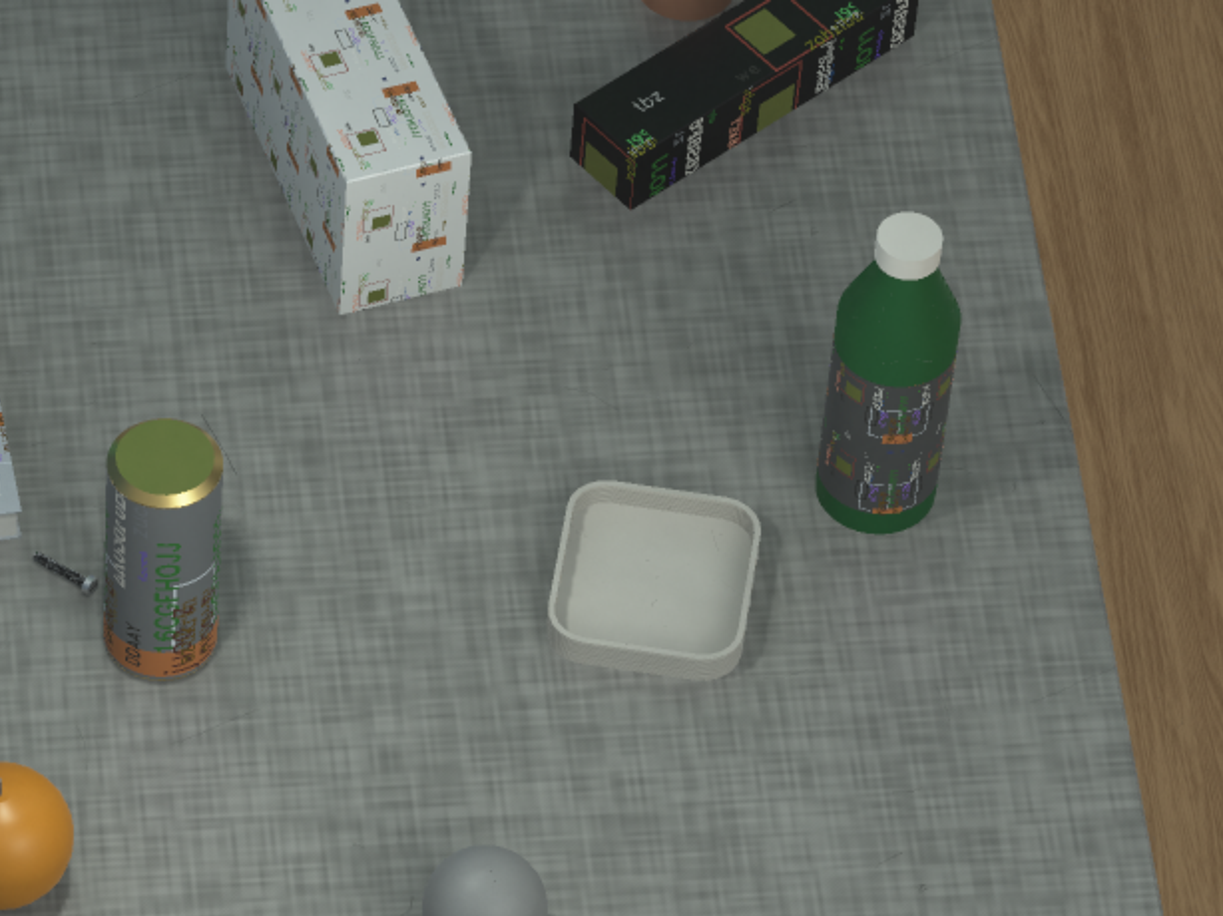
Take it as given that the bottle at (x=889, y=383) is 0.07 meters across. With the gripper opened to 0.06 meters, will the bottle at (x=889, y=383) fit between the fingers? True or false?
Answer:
False.
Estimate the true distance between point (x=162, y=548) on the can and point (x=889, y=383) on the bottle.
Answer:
About 0.44 meters.
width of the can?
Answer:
About 0.07 meters.
